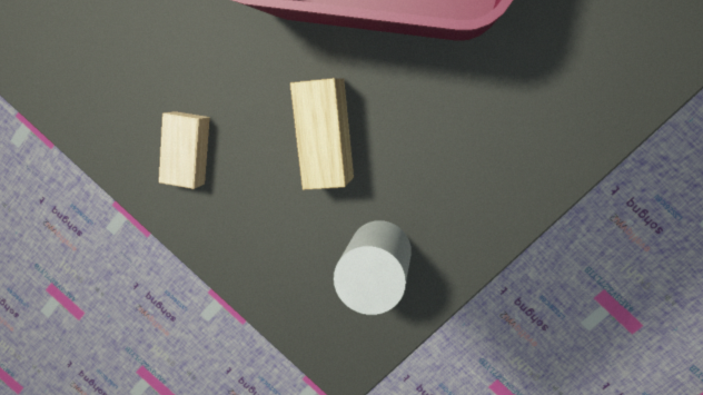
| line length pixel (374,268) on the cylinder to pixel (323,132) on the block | 9.5 cm |
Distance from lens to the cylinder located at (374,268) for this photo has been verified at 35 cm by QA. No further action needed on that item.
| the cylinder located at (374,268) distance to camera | 35 cm |
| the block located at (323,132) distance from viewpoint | 36.5 cm |
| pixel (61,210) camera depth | 151.6 cm |
